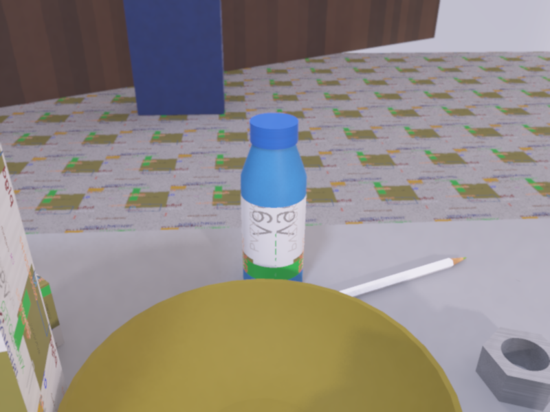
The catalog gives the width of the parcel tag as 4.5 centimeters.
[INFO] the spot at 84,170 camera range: 232.9 centimeters
